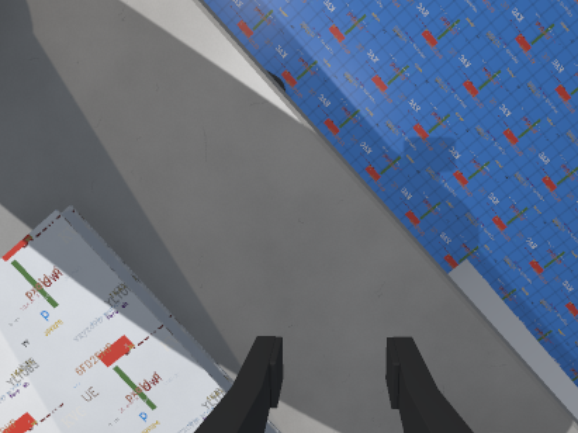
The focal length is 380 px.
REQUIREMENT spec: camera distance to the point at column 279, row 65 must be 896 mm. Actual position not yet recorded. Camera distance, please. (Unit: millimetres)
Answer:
1006 mm
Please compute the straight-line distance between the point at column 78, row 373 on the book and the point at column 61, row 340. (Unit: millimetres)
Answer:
19 mm
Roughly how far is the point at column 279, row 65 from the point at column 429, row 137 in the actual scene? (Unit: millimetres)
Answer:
452 mm
